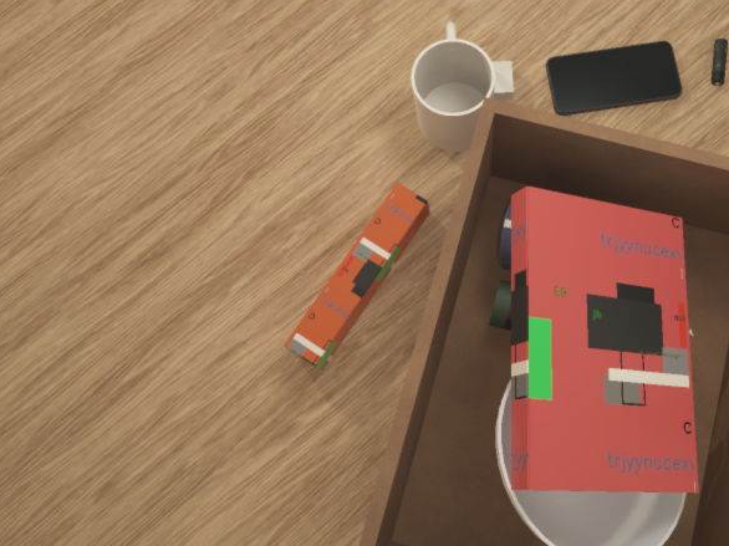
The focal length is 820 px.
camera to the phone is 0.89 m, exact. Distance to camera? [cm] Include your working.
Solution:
Distance from the camera = 89.0 cm, as given
Answer: 89.0 cm
